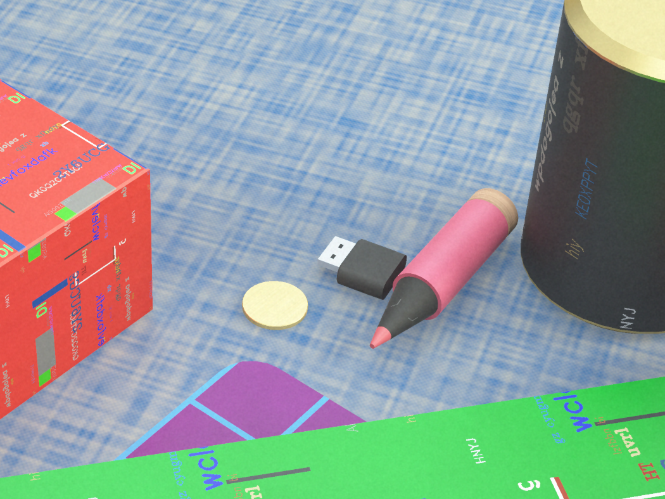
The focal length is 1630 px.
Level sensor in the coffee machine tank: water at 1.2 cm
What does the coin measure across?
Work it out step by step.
Distance from the camera ~ 55.7 cm
Endpoints: (242, 305), (307, 305)
Size in the image = 307 - 242 = 65 px
Actual size = distance from the camera * size in the image / focal length = 55.7 * 65 / 1630 = 2.2 cm
